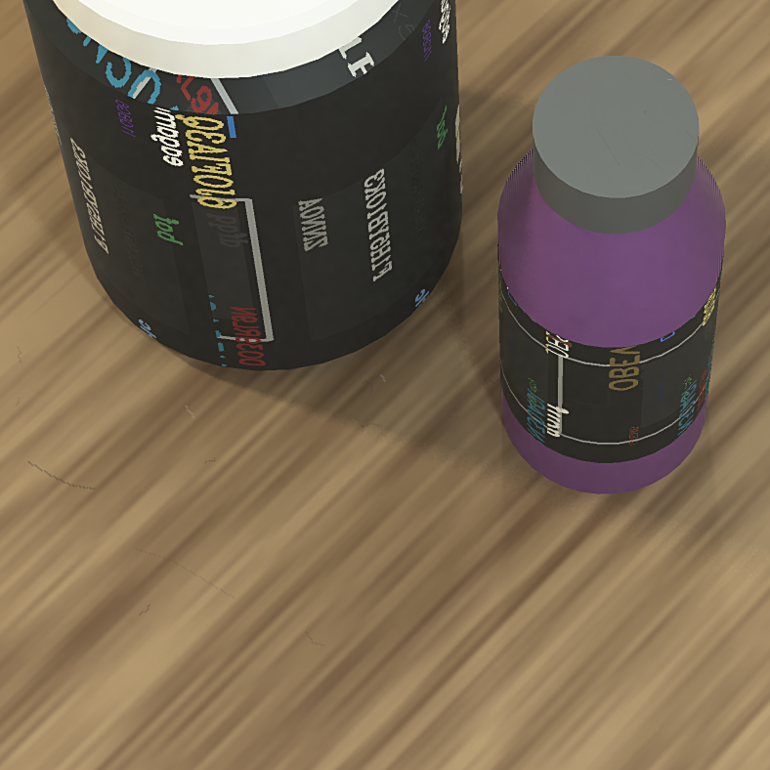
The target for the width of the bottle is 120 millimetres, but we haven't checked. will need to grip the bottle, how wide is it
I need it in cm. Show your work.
Distance ≈ 60.6 cm
Edges: (498, 275), (720, 275)
Size in the image = 720 − 498 = 222 px
Focal length ≈ 3210 px
Real size = distance × size in the image ÷ focal length = 60.6 × 222 ÷ 3210 = 4.2 cm
